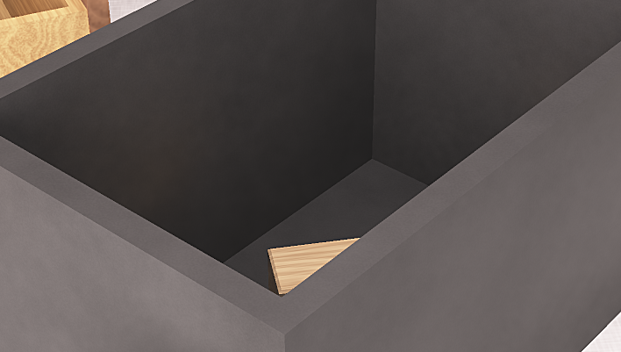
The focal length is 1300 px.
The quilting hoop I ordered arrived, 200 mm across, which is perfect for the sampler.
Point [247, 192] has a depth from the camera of 710 mm.
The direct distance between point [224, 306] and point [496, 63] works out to 304 mm.
